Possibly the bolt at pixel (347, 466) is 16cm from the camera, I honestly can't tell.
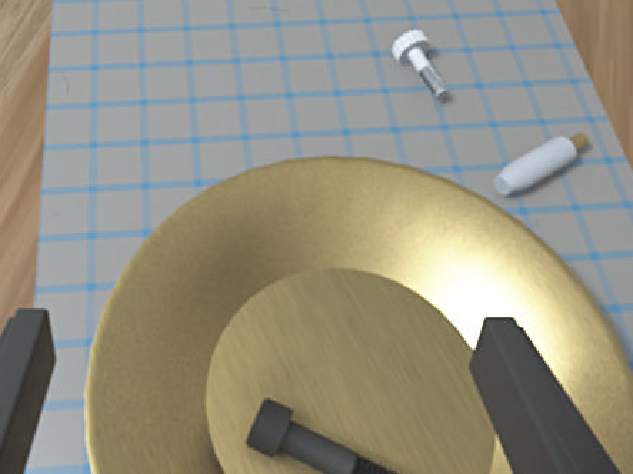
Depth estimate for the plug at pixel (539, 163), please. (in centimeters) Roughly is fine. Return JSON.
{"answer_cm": 26}

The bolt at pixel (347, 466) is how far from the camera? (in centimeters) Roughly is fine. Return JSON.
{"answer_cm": 20}

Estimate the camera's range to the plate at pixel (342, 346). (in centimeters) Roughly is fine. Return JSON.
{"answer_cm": 23}

